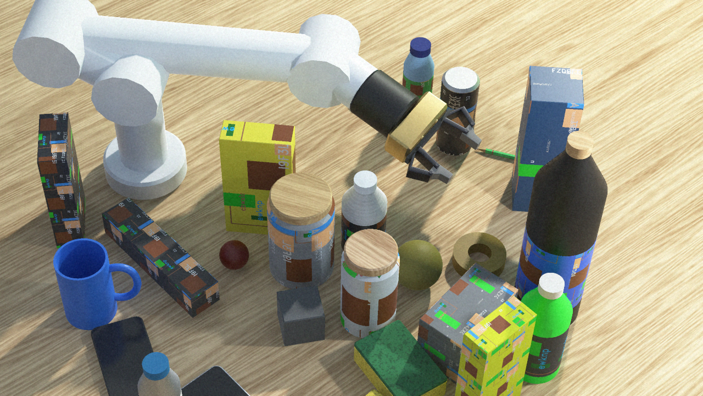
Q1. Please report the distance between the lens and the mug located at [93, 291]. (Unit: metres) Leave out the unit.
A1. 1.63

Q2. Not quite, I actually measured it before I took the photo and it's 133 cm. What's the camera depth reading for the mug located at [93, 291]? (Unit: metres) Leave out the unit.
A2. 1.33

